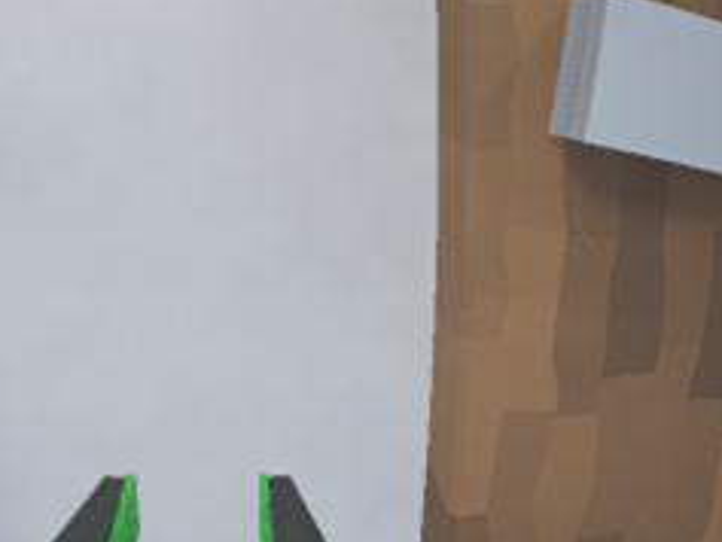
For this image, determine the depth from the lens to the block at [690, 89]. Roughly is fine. About 6 in from the camera.
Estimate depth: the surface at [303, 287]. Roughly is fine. Approximately 40 in.
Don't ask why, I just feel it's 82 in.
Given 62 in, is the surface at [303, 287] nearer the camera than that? yes
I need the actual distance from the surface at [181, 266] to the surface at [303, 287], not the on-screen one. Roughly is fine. About 6 in.
